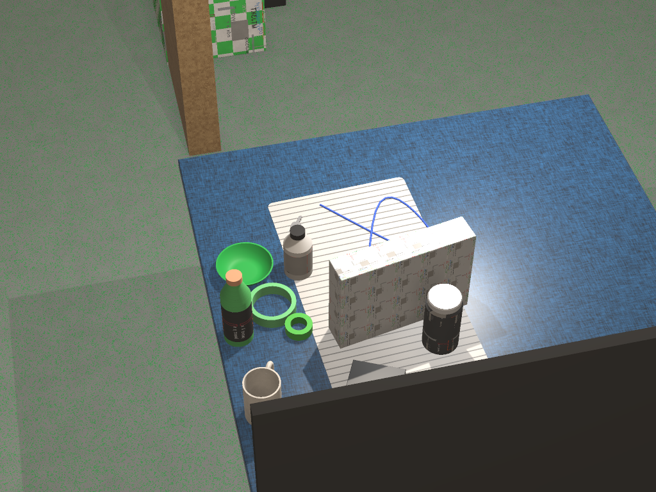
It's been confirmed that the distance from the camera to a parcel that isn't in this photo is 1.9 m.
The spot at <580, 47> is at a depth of 4.3 m.
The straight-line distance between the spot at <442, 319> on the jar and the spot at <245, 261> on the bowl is 0.5 m.
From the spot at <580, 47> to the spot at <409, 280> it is 2.3 m.
